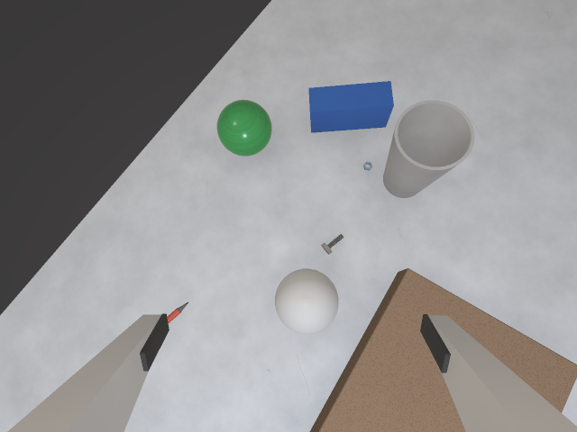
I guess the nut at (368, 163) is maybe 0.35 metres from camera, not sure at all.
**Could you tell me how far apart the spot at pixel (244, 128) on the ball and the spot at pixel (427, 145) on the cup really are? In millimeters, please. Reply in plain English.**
202 millimetres

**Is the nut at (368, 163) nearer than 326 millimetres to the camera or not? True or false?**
false

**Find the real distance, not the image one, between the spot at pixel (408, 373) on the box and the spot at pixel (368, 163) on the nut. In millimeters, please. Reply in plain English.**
My estimate is 237 millimetres.

